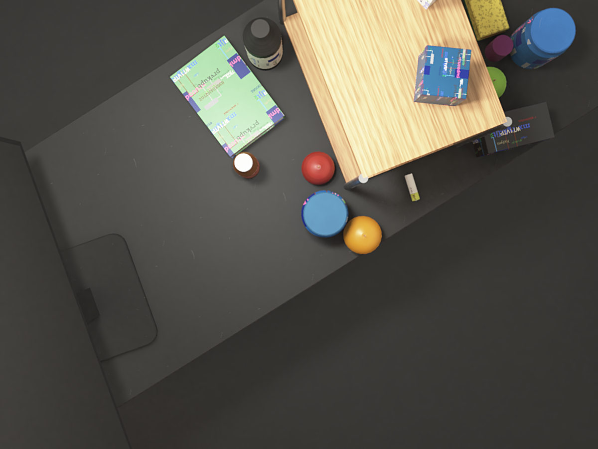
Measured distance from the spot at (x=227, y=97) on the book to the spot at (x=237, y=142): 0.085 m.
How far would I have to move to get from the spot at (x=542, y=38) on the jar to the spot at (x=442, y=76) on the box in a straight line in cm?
Roughly 34.4 centimeters.
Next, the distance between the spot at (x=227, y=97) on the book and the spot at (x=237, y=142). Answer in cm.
8.5 centimeters.
